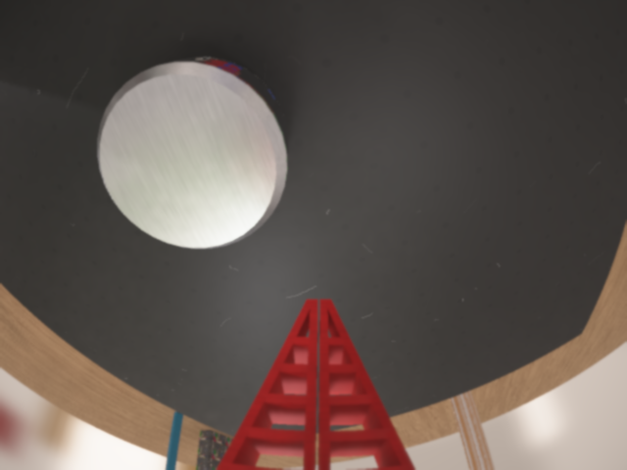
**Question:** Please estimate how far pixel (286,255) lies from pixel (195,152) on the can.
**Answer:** Approximately 9.4 centimetres.

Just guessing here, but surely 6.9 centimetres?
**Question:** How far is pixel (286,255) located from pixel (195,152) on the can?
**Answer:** The distance is about 9.4 centimetres.

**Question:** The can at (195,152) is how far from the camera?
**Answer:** Somewhere near 10.4 centimetres.

